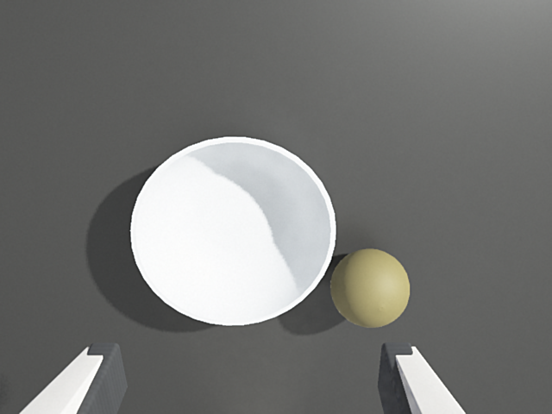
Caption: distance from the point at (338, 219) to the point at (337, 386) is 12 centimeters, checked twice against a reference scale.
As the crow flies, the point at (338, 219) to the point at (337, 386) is 12 centimeters.
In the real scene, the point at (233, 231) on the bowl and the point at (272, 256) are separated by 3 centimeters, point to point.
